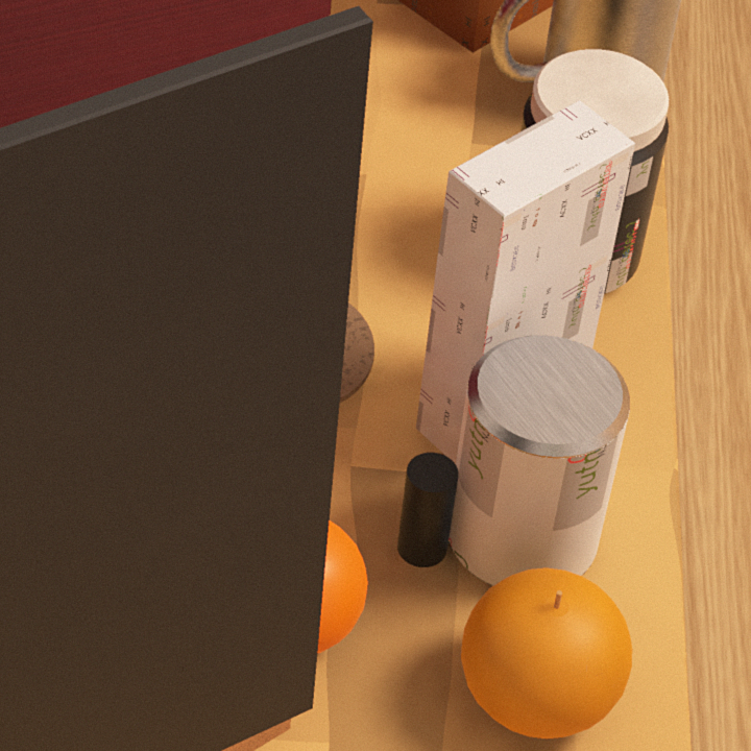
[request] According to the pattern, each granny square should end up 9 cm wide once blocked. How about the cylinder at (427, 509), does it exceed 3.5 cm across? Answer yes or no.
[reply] No.
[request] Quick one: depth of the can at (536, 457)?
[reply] 101.2 cm.
